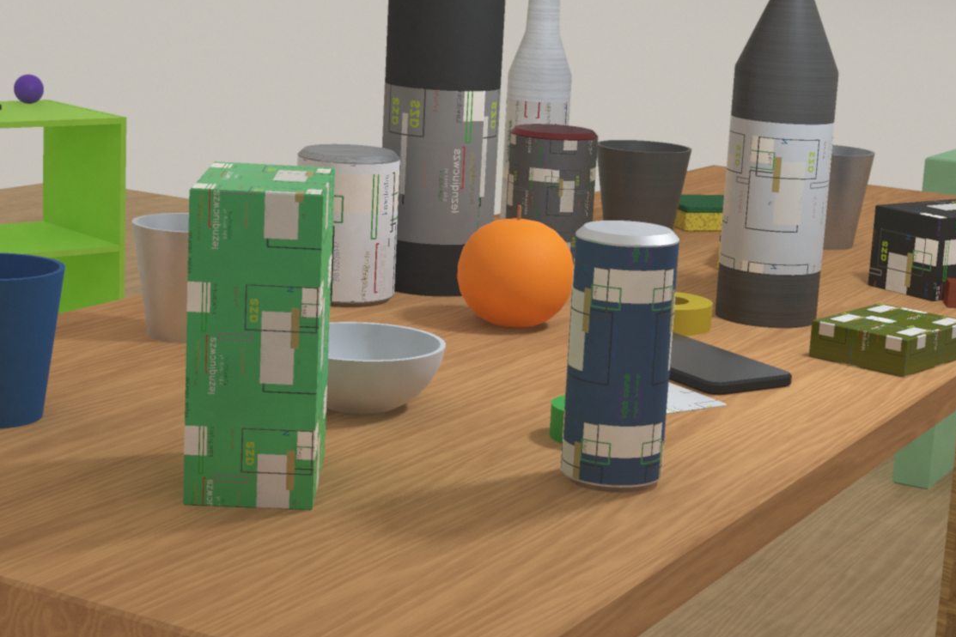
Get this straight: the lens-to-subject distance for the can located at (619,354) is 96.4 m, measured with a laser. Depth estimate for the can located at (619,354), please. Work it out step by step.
96.4 m can't be right, so I'll go by the picture.
Actual size ≈ 13.8 cm
Edges: (608, 491), (628, 222)
Size in pixels = sqrt((628 - 608)^2 + (491 - 222)^2) = 270 px
Focal length ≈ 1890 px
Depth = focal length * actual size / size in pixels = 1890 * 13.8 / 270 = 96.6 cm
